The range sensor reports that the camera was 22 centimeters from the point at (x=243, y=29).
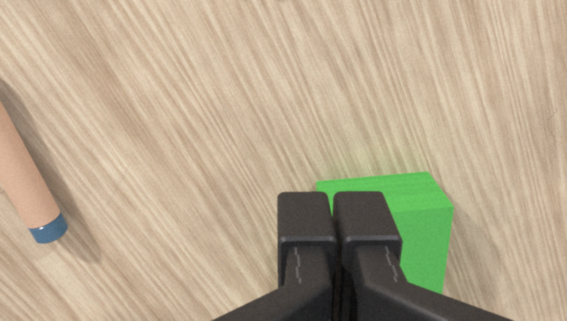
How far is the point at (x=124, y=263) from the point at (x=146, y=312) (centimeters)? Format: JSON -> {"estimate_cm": 3.9}
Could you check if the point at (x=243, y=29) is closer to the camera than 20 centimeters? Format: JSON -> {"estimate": false}
